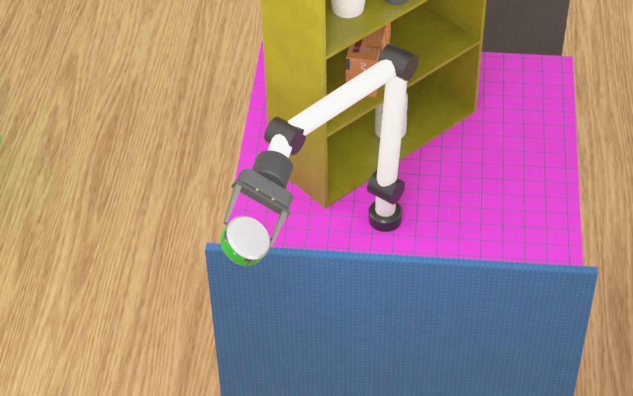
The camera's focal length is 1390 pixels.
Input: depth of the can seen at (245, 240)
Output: 2.43 metres
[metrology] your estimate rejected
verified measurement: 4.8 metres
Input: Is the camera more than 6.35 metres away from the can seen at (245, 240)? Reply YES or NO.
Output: NO
